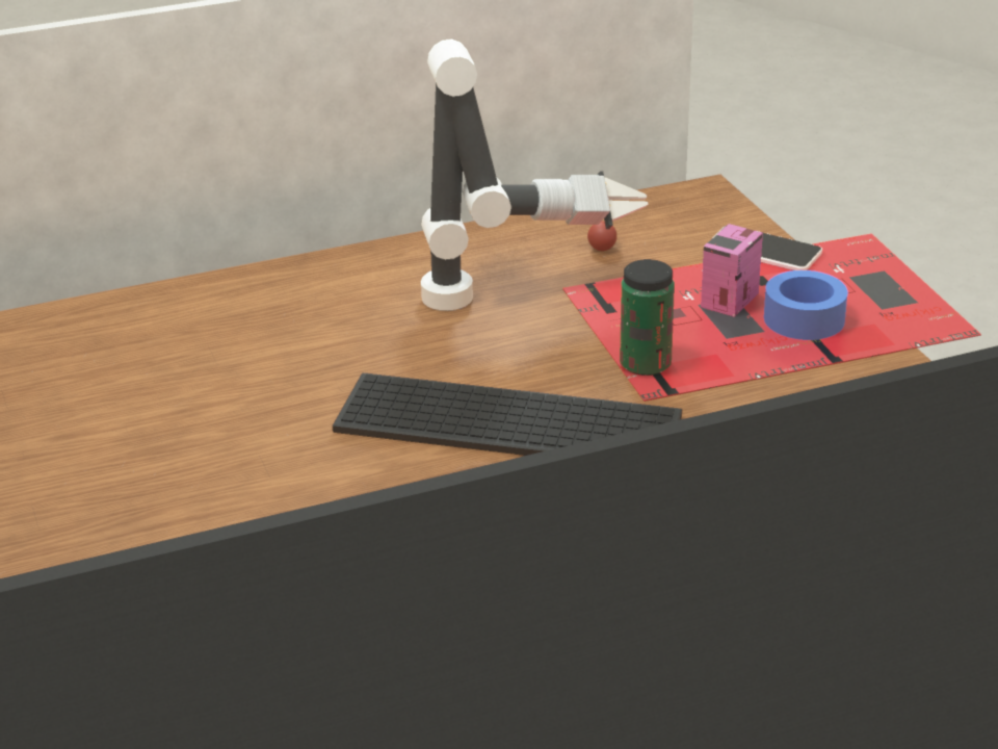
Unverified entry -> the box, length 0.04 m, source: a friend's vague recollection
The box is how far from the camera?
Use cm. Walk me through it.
True size ~ 12.6 cm
Edge pixels: (728, 314), (734, 226)
Apparent size = sqrt((734 - 728)**2 + (314 - 226)**2) = 88 px
Focal length ~ 1770 px
Distance from the camera = focal length * true size / apparent size = 1770 * 12.6 / 88 = 253.4 cm
